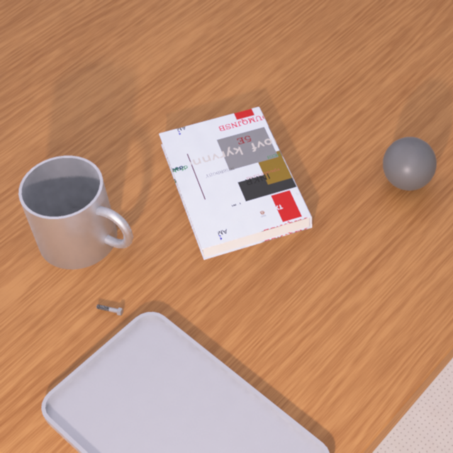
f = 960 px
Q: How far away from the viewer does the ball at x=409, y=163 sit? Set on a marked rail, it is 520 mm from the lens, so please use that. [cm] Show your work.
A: Depth ≈ 52.0 cm, as given
There's nothing to calculate: the depth is 52.0 cm.
